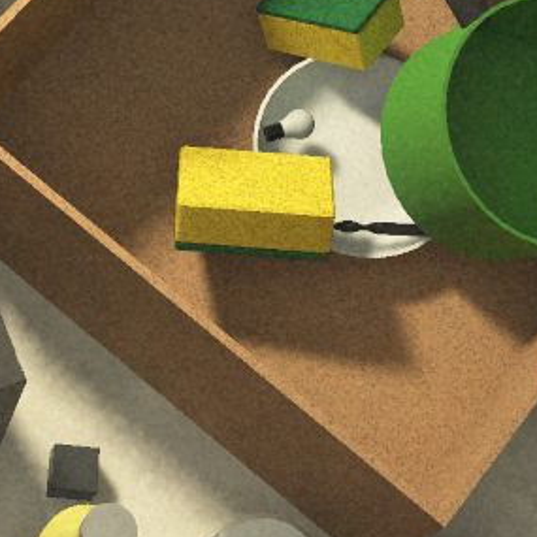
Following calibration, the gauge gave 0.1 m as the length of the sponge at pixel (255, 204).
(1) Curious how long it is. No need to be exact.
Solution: 0.1 m
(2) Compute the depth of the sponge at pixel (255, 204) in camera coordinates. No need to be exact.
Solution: 1.2 m
